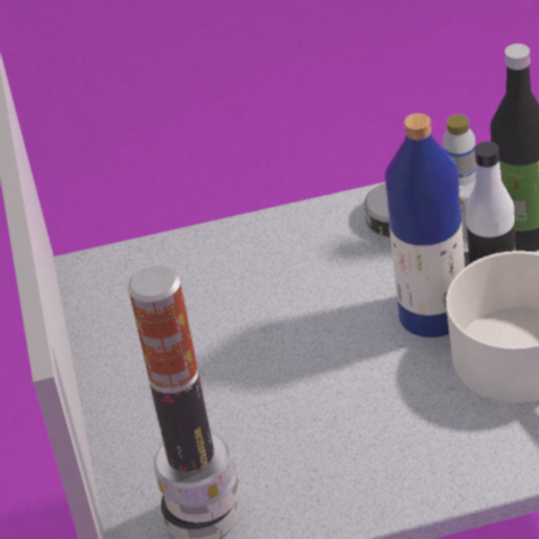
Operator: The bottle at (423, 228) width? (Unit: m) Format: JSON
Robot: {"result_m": 0.09}
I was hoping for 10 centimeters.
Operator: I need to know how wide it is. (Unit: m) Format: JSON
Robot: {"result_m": 0.09}
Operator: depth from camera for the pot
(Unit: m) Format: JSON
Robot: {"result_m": 2.3}
